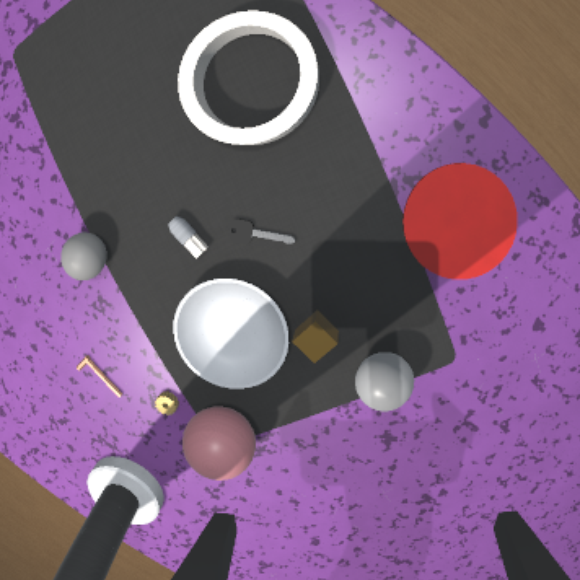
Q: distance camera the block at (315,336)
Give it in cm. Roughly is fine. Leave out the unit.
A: 33
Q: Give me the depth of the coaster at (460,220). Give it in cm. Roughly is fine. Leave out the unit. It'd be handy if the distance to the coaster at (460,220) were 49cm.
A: 31
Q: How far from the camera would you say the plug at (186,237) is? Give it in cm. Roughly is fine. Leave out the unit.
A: 33
